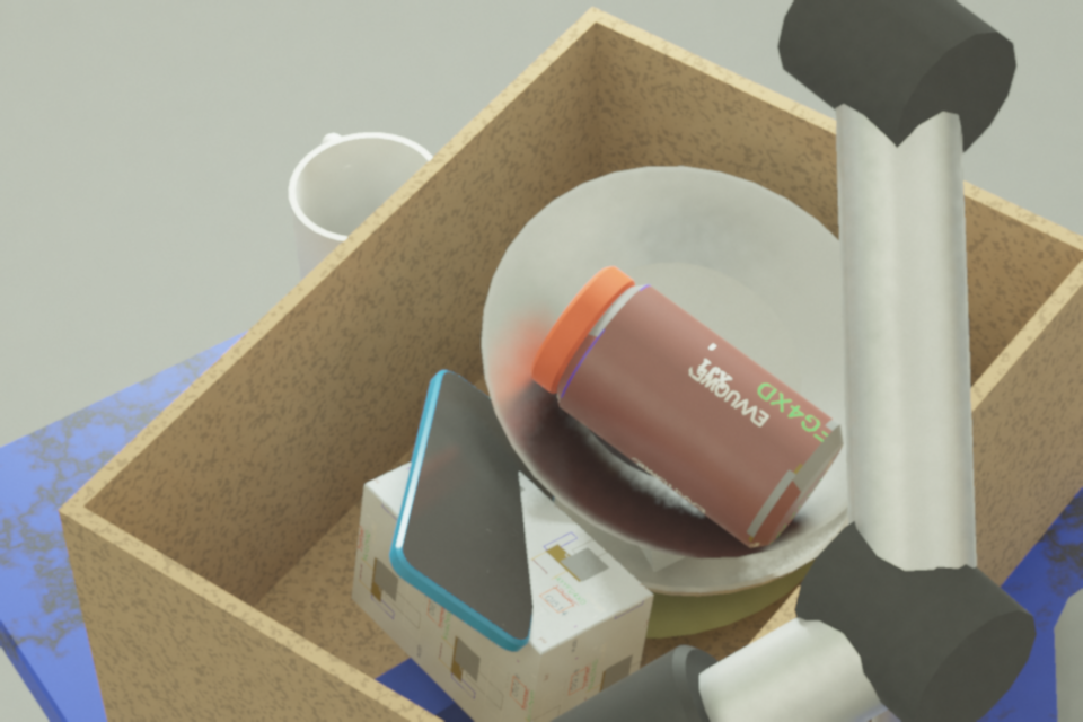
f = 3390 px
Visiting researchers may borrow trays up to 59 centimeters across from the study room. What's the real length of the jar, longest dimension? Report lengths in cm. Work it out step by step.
Depth ≈ 152.7 cm
Endpoints: (563, 314), (809, 496)
Size in the image = √((809 − 563)² + (496 − 314)²) = 306 px
Real size = depth × size in the image ÷ focal length = 152.7 × 306 ÷ 3390 = 13.8 cm
